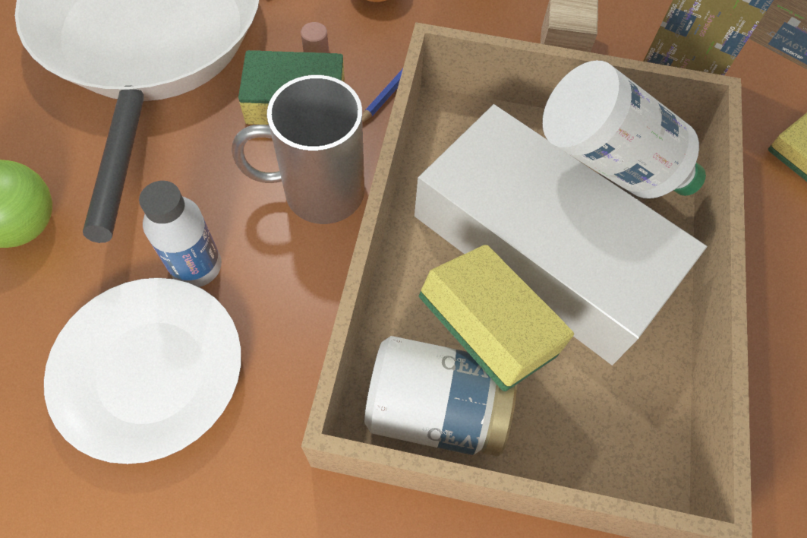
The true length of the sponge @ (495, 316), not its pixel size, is 101 mm.
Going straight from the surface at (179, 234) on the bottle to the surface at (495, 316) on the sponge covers 246 mm.
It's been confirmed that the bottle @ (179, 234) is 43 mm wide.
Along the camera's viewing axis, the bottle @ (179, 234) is 514 mm out.
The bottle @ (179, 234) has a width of 43 mm.
